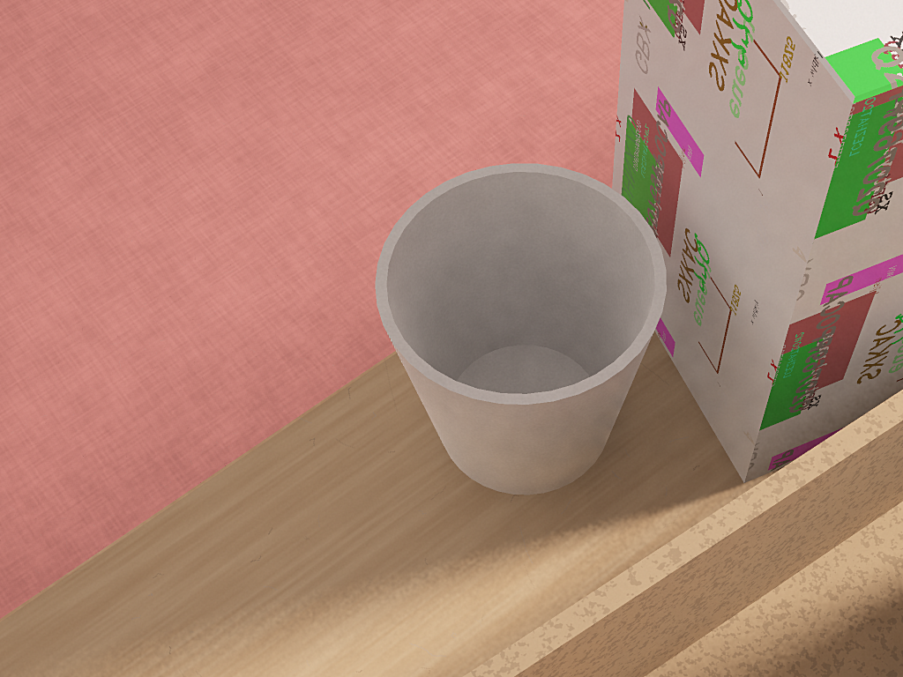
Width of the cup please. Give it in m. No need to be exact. Approx. 0.07 meters
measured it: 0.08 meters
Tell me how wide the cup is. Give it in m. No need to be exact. 0.08 meters
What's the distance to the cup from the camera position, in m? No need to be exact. Approx. 0.45 meters
